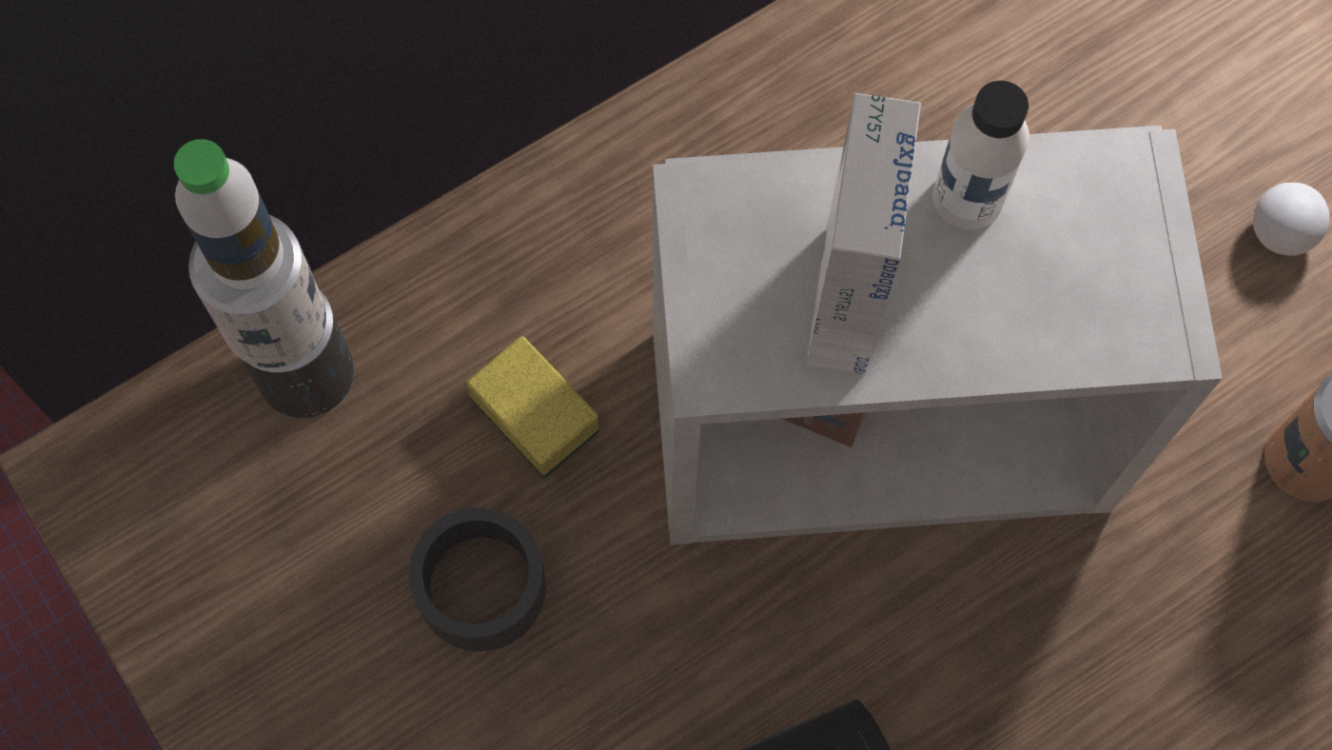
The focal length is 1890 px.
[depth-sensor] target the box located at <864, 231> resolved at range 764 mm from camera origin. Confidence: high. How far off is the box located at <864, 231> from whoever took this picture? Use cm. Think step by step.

Distance = 76.4 cm (your figure)
Answer: 76.4 cm
